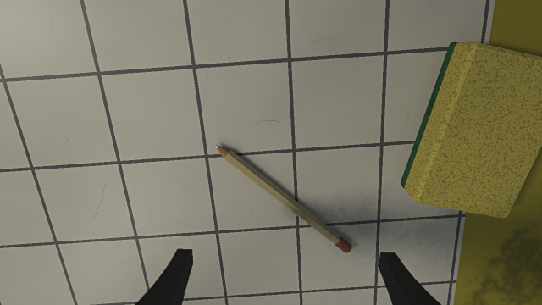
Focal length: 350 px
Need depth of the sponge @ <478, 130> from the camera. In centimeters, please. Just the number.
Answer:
19.3
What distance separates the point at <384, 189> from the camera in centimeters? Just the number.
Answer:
23.3
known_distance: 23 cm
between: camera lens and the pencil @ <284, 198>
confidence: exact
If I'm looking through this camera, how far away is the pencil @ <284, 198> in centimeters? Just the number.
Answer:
23
